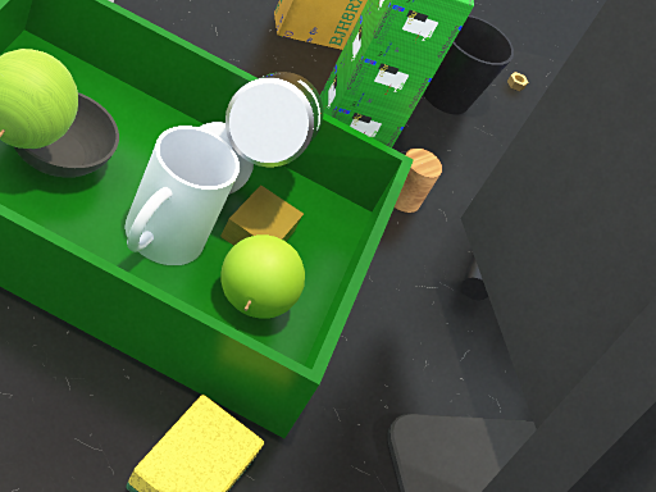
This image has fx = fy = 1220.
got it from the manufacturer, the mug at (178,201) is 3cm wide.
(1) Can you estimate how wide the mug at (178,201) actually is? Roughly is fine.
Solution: 3cm
